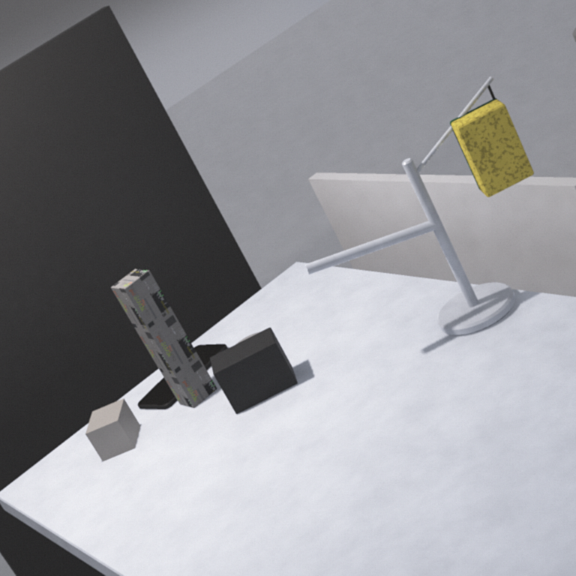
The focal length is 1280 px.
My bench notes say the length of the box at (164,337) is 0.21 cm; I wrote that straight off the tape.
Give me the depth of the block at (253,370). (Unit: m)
About 1.71 meters

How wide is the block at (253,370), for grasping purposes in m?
About 0.1 meters

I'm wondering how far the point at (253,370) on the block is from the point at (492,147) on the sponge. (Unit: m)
About 0.44 meters

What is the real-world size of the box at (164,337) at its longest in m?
0.21 cm can't be right. It looks like about 0.21 meters.

